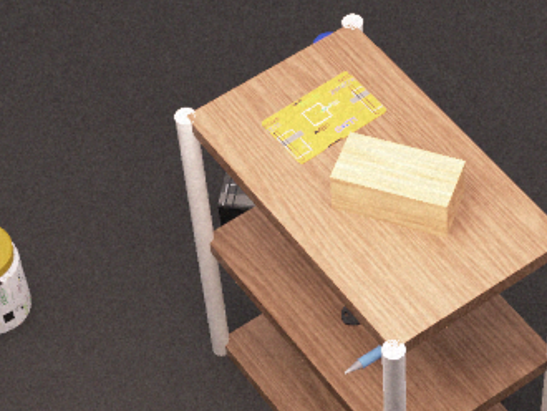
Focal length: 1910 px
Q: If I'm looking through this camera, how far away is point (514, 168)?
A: 1.9m
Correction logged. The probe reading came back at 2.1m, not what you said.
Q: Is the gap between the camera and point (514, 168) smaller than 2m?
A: no
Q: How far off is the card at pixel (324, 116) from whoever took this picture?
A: 1.7m
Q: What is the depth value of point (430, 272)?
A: 1.6m
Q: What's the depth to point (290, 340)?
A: 1.8m
